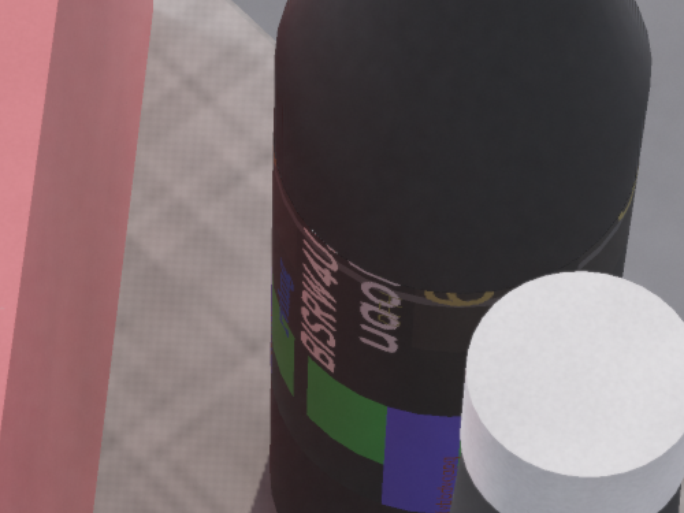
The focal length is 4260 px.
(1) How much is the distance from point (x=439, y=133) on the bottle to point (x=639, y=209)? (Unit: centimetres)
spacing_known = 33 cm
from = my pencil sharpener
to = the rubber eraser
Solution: 118 centimeters
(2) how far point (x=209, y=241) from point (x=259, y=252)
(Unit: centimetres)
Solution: 1 centimeter
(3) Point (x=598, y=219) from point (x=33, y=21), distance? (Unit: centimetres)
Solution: 10.1 centimeters
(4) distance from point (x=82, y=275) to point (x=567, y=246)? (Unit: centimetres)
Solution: 9.3 centimeters
